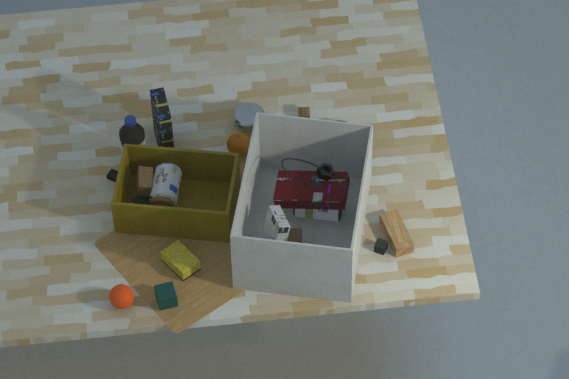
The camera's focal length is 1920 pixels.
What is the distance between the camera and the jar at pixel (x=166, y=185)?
It's about 4.89 m away.
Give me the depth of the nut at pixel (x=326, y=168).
Looks like 4.87 m.
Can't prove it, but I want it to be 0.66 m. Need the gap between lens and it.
I'd estimate 4.87 m.
